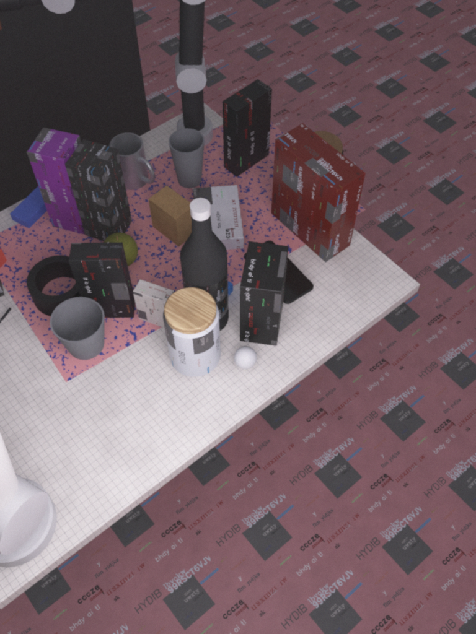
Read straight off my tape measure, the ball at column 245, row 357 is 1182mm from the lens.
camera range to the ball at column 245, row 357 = 1182mm
